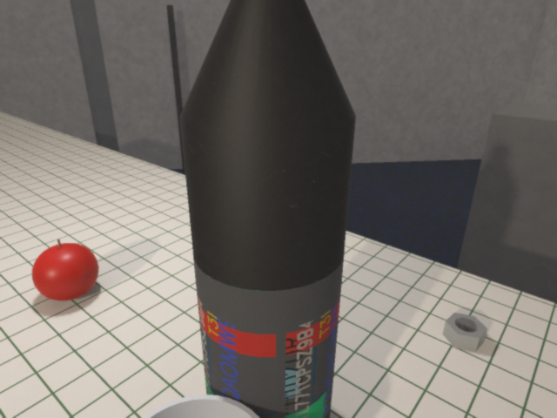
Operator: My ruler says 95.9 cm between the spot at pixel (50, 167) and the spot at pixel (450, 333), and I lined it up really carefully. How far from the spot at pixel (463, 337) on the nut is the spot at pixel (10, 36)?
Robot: 447.9 cm
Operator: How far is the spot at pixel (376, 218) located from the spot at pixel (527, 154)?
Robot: 173.1 cm
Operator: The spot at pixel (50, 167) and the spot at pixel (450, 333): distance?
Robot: 95.9 cm
